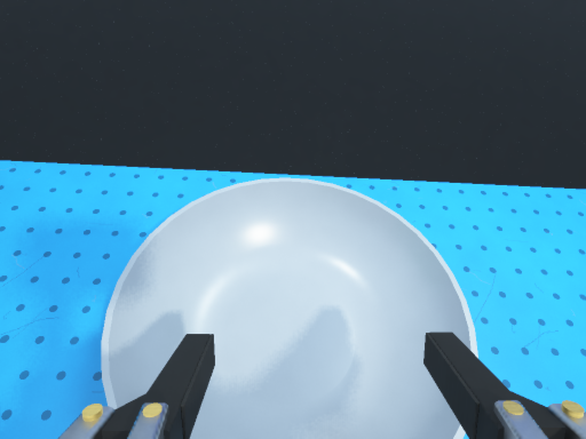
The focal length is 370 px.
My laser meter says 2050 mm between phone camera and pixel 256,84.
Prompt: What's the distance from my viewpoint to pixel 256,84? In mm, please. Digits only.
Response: 2050

